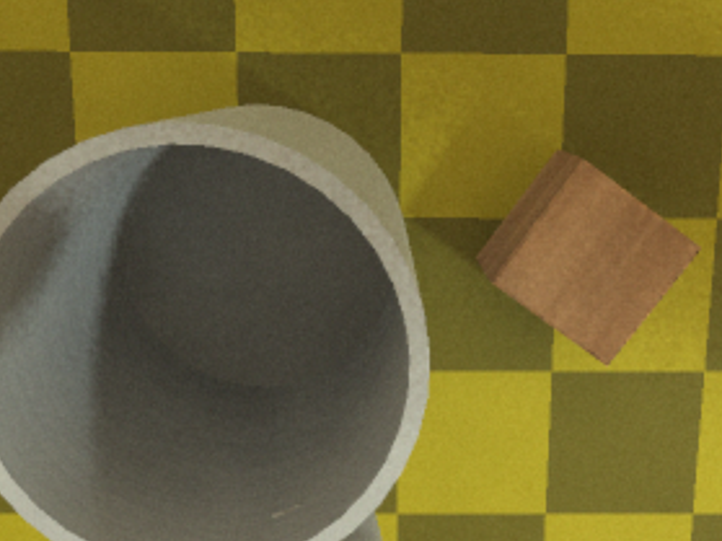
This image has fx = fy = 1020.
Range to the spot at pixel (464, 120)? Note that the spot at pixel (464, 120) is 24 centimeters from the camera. The depth is 24 centimeters.
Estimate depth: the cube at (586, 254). 21.3 centimeters.
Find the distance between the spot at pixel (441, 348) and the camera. The depth is 25 centimeters.
